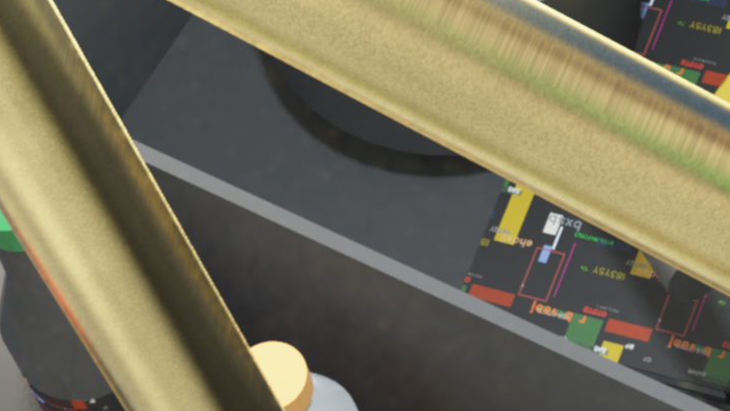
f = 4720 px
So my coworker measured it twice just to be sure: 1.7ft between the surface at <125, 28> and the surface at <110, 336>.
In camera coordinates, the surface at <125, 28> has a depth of 6.8ft.
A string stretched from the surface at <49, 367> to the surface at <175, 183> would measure 0.3ft.
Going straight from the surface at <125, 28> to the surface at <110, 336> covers 1.7ft.
